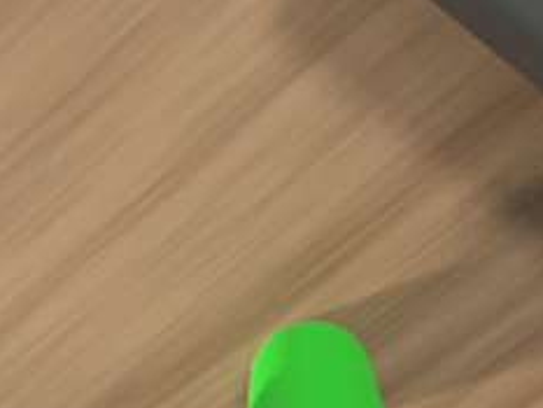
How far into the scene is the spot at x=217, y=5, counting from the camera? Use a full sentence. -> The z-distance from the camera to the spot at x=217, y=5 is 118 mm.
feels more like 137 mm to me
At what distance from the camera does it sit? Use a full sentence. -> The camera is separated from the spot at x=217, y=5 by 118 mm.
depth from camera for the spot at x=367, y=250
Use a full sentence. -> Seen from the camera, the spot at x=367, y=250 lies at a depth of 124 mm.
